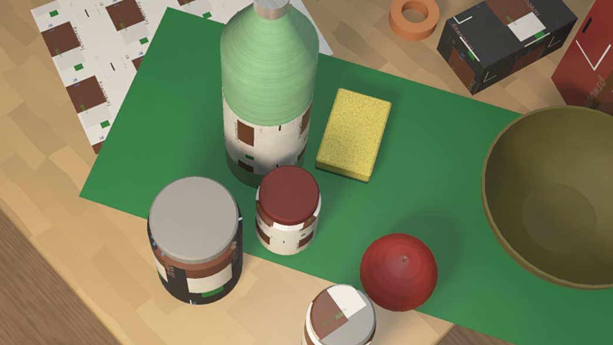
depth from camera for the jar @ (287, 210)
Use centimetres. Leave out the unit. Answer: 91.6
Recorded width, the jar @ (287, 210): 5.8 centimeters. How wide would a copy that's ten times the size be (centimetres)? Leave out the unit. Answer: 58
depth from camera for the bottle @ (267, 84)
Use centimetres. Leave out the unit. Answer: 78.7
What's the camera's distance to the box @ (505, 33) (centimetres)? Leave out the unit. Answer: 100.5
